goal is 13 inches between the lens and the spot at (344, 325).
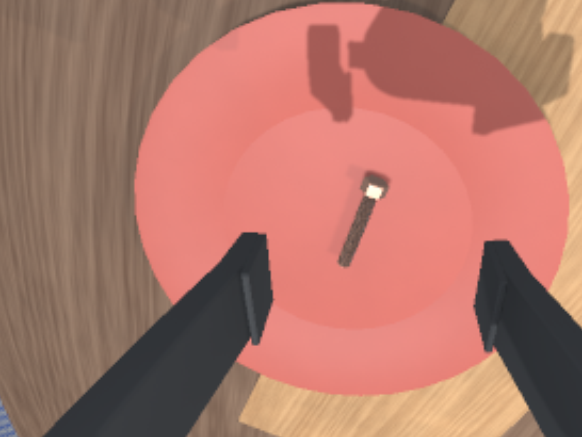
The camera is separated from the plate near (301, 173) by 10 inches.
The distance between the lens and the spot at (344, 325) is 12 inches.
